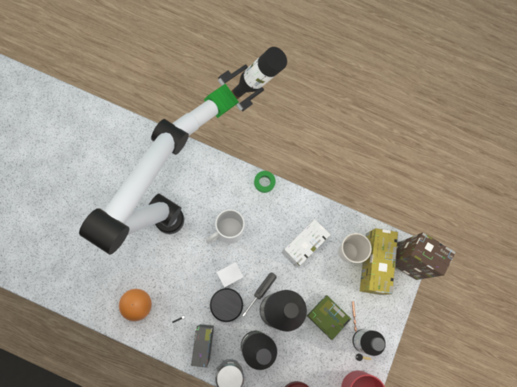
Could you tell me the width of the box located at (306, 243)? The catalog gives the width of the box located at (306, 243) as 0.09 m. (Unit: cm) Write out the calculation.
Physical size ≈ 9.0 cm, as given
So the width is 9.0 cm.
